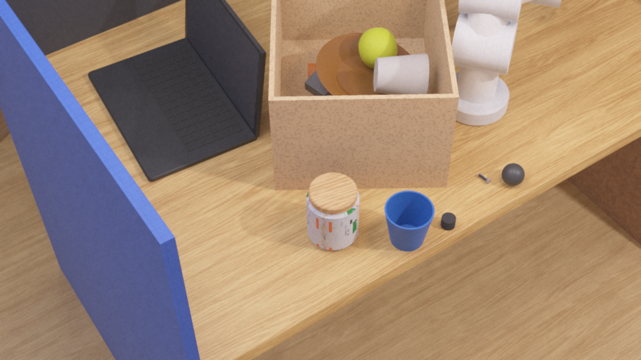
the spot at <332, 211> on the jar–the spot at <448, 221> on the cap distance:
0.22 metres.
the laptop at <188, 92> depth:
1.83 metres.
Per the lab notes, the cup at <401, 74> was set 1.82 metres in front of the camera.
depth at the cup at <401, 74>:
1.82 metres.
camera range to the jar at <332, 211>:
1.66 metres.
